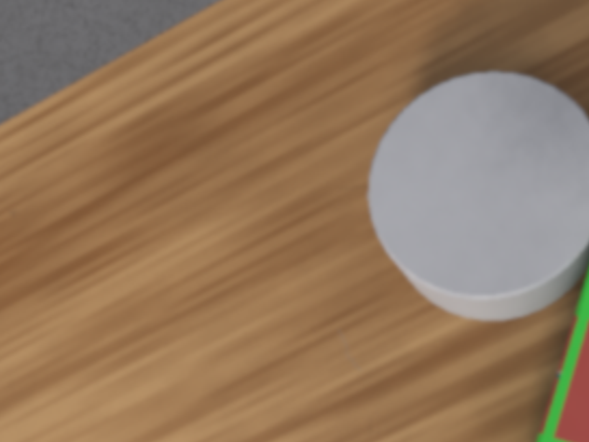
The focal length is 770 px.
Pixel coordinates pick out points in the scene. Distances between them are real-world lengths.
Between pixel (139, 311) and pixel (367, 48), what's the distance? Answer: 9.7 centimetres
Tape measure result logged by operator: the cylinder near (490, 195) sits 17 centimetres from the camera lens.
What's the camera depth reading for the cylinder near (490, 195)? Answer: 17 centimetres
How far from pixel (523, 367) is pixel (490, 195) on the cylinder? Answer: 4.5 centimetres
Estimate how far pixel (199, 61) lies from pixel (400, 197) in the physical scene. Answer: 9 centimetres
